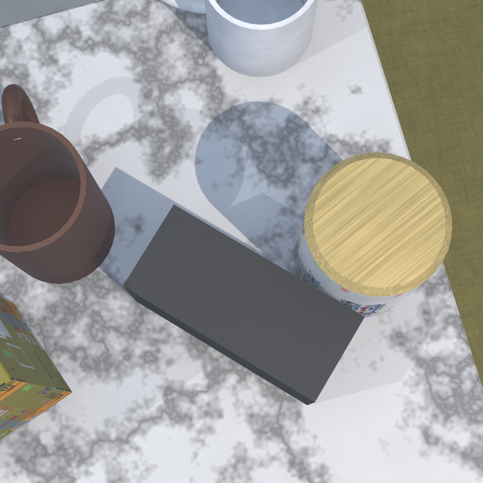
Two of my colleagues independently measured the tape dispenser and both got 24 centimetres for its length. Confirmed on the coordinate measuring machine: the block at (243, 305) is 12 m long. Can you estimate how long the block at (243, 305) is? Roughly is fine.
About 12 centimetres, going by the photo. Is 12 m a typo?
